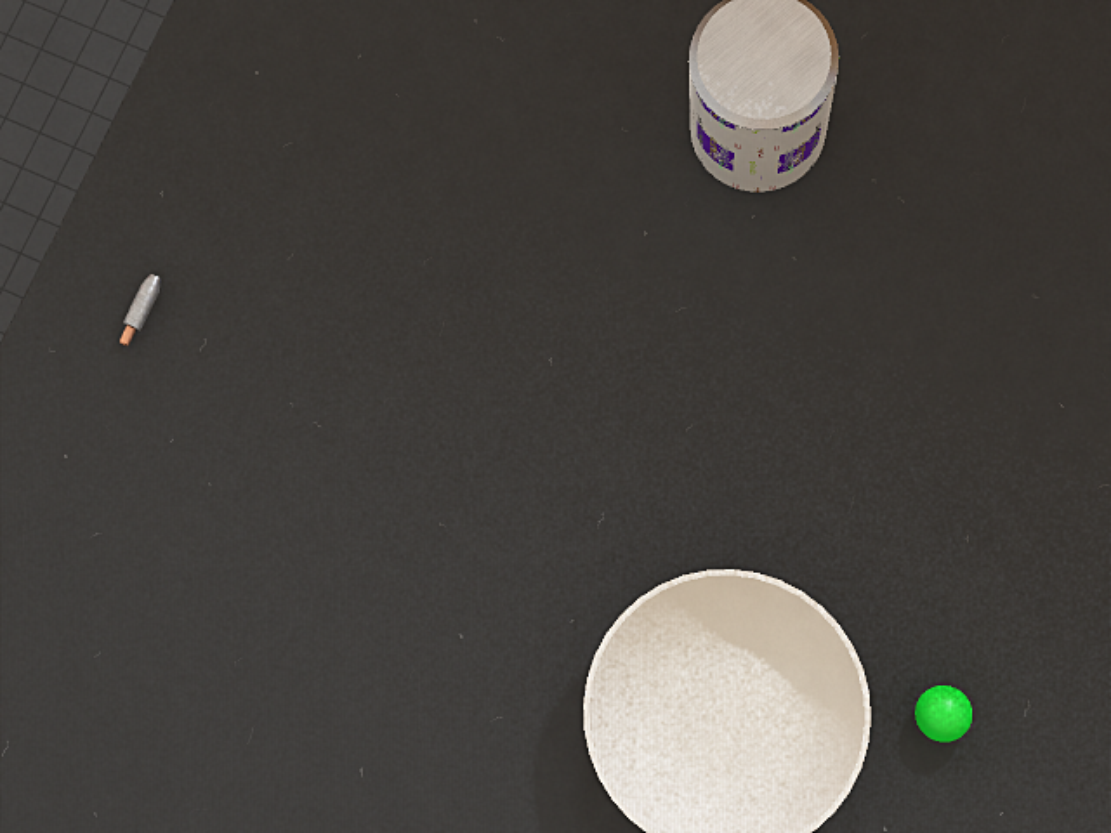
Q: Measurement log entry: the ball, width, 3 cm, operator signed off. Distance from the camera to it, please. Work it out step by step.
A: Physical size ≈ 3.0 cm (given)
Endpoints: (915, 714), (971, 714)
Apparent size = 971 - 915 = 56 px
Focal length ≈ 1890 px
Depth = focal length × physical size / apparent size = 1890 × 3.0 / 56 = 101.2 cm
